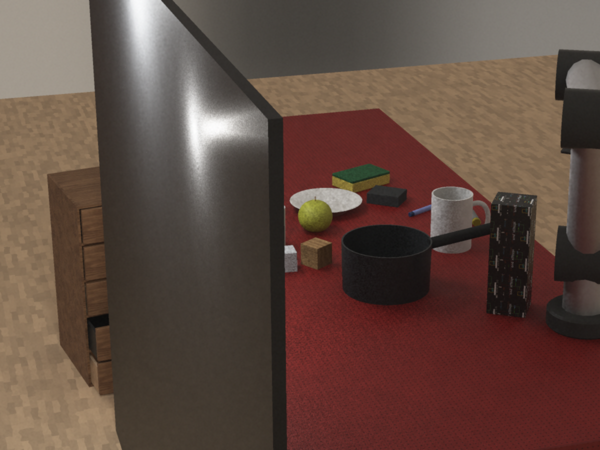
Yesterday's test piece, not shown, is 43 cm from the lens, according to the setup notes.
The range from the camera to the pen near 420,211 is 300 cm.
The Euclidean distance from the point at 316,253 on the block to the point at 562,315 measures 52 cm.
